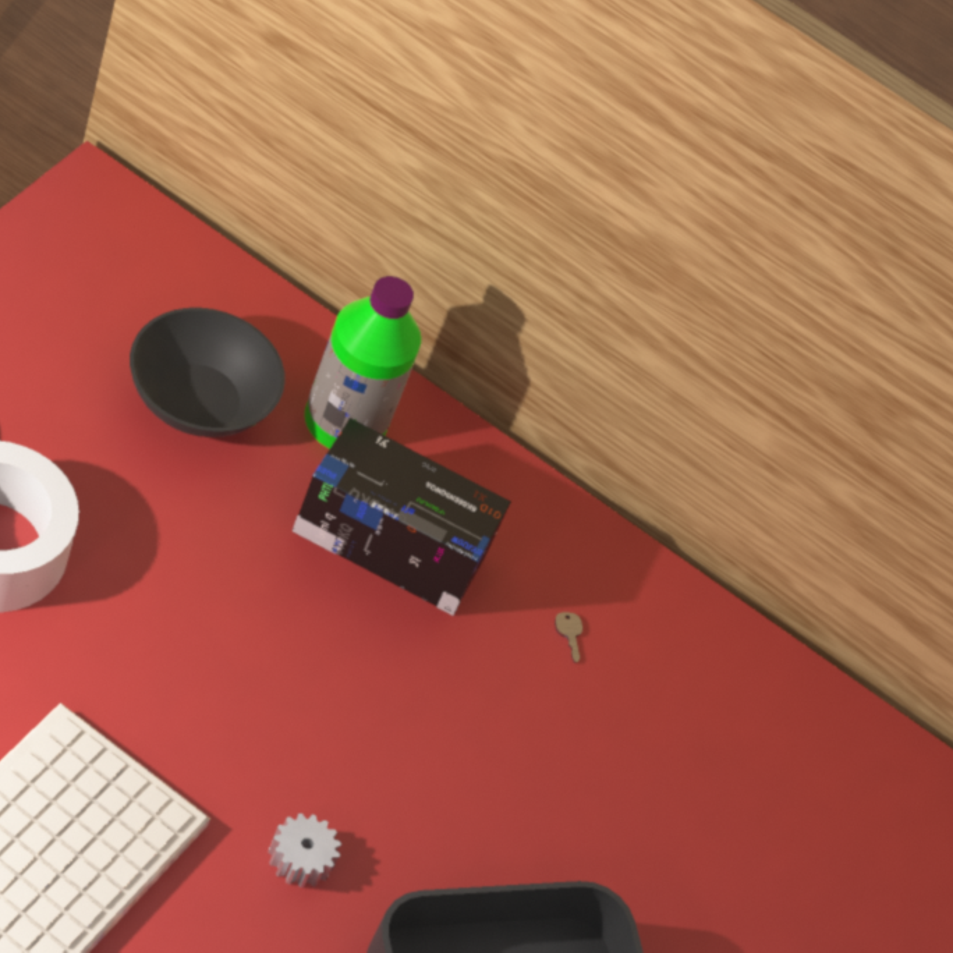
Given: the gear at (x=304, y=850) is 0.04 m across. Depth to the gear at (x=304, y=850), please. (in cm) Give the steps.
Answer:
Physical span = 4.0 cm (your figure)
Edges: (275, 836), (334, 865)
Span in the image = √((334 − 275)² + (865 − 836)²) = 66 px
Focal length ≈ 2720 px
Distance from the camera = focal length × physical span / span in the image = 2720 × 4.0 / 66 = 164.8 cm
